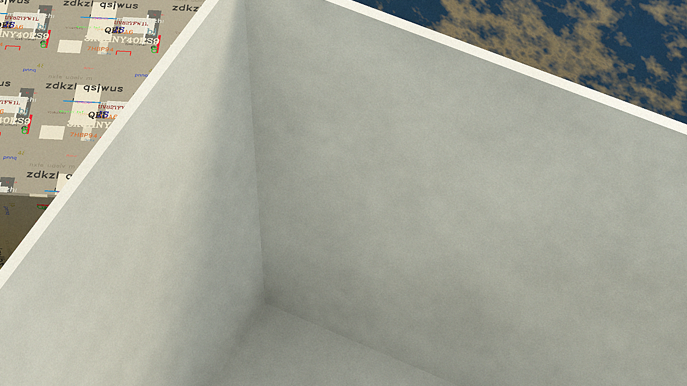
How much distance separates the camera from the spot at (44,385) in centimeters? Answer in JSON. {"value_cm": 68.4}
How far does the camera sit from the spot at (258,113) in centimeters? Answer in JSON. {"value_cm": 77.3}
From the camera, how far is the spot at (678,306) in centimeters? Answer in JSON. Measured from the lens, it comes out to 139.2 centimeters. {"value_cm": 139.2}
